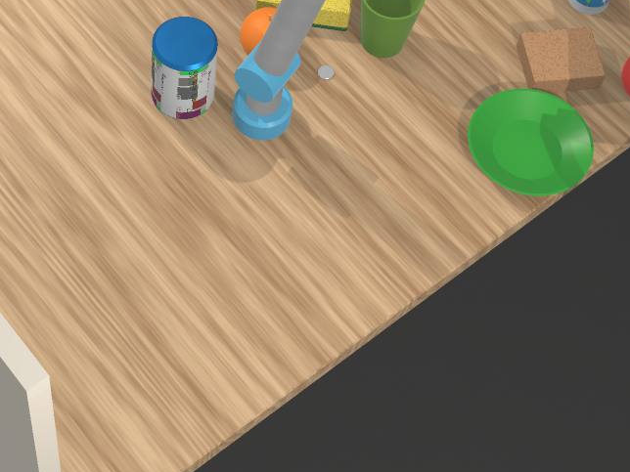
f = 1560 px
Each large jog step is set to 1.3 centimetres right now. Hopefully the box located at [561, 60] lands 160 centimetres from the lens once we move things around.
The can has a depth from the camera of 173 centimetres.
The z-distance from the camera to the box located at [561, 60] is 184 centimetres.
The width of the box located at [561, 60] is 9 centimetres.
